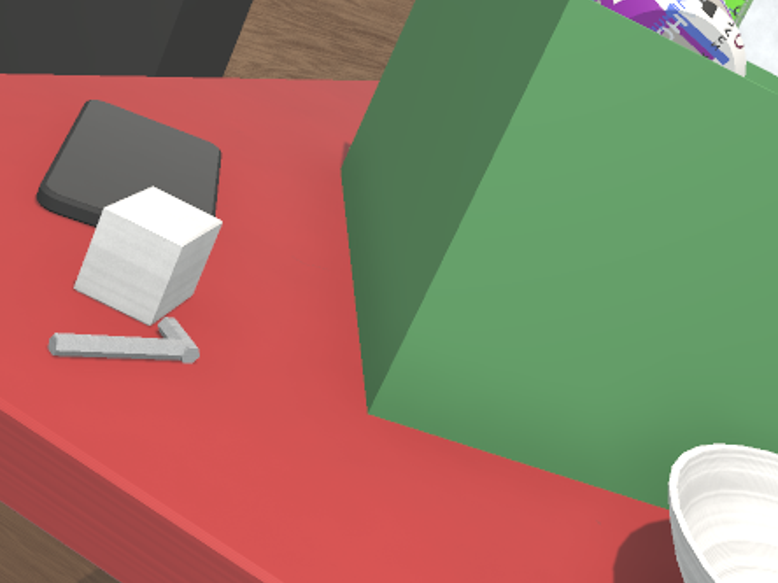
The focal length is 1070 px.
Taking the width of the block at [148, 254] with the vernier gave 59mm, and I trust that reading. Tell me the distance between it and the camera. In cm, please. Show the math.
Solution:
Actual span ≈ 5.9 cm, as given
Edges: (96, 230), (198, 279)
Apparent span = sqrt((198 - 96)^2 + (279 - 230)^2) = 113 px
Depth = focal length * actual span / apparent span = 1070 * 5.9 / 113 = 55.9 cm
